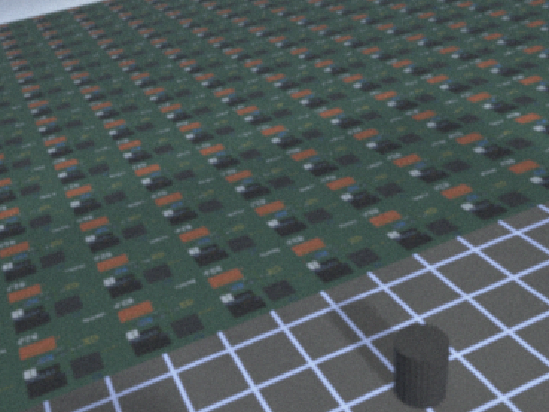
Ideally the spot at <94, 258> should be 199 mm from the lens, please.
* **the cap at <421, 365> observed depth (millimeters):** 210
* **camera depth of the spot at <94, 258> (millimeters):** 1626
